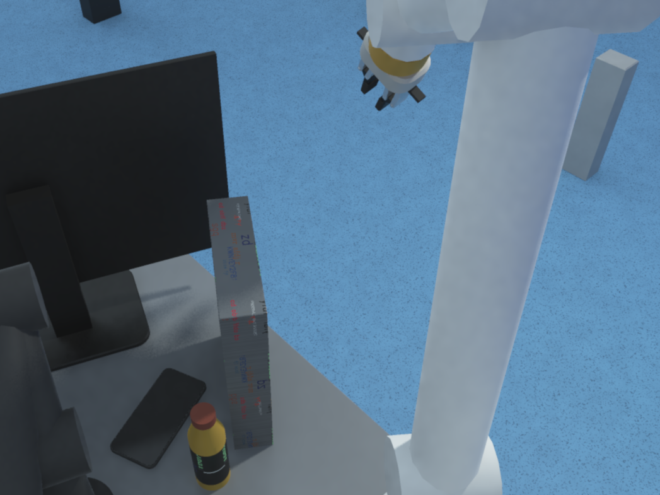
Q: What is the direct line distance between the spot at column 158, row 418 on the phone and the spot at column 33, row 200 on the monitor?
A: My estimate is 34.3 centimeters.
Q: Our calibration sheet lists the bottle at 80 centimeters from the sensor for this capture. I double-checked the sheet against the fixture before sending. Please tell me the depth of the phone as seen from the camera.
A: It's 93.1 centimeters away.
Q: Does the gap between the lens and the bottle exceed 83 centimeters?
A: No.
